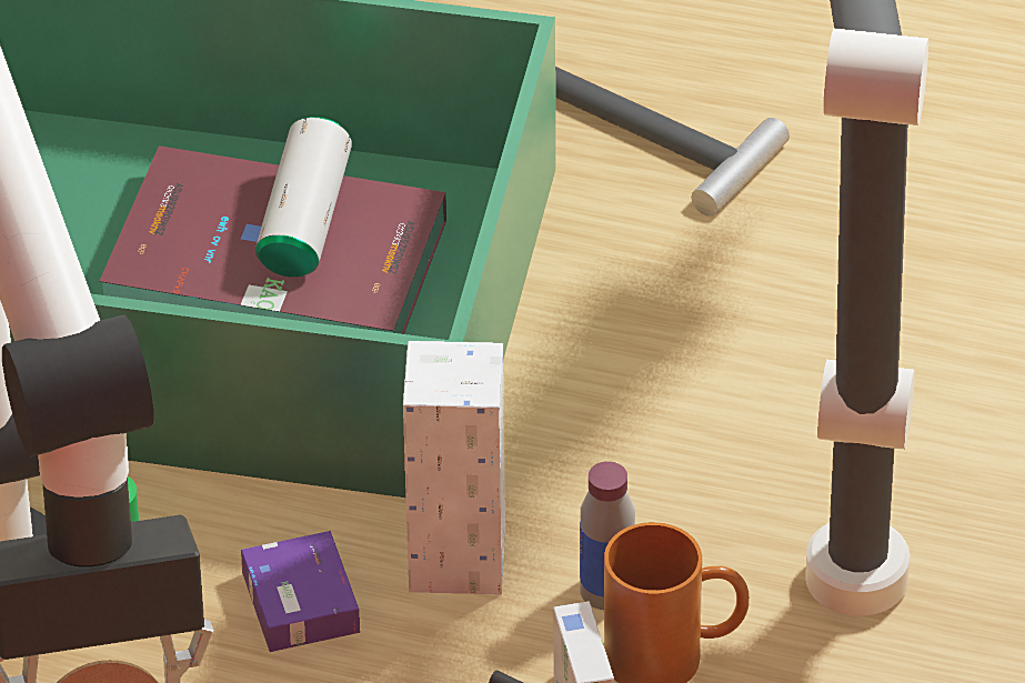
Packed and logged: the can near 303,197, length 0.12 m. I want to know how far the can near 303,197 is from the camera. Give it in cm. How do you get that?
Physical size ≈ 12.0 cm (from the question)
Edges: (281, 275), (326, 118)
Size in pixels = √((326 − 281)² + (275 − 118)²) = 163 px
Focal length ≈ 5220 px
Distance from the camera = focal length × physical size ÷ size in pixels = 5220 × 12.0 ÷ 163 = 384.3 cm
